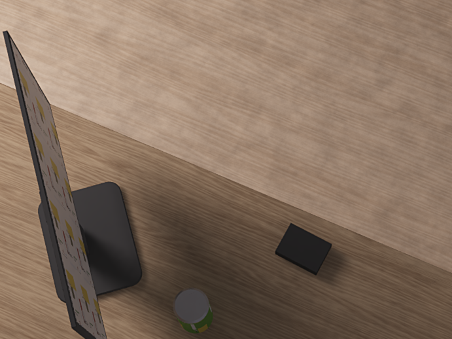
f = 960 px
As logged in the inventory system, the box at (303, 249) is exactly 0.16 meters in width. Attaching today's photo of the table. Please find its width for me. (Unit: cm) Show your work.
True size = 16.0 cm (from the question)
No estimate is needed, so the answer is 16.0 cm.
